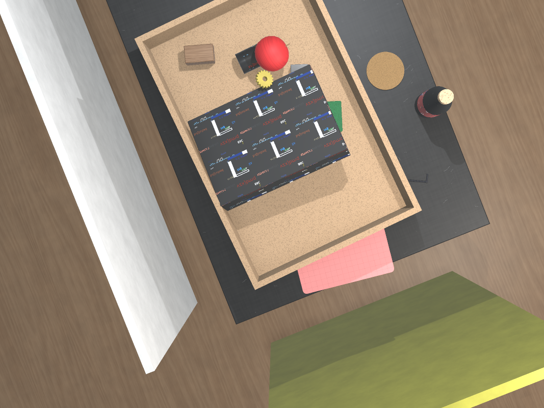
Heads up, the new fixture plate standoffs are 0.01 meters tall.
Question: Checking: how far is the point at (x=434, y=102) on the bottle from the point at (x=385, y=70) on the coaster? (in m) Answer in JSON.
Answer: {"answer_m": 0.2}

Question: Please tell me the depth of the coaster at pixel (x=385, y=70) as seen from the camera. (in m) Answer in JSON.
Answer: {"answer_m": 2.1}

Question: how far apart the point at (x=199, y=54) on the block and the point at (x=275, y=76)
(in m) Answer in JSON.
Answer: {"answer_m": 0.2}

